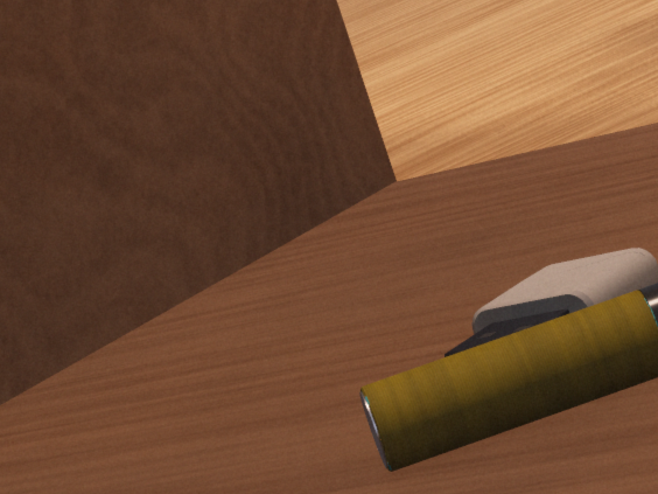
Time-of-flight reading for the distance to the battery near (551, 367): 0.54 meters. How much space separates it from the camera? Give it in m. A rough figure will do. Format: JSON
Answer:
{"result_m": 0.54}
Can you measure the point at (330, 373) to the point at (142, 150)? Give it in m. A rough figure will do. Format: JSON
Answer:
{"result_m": 0.15}
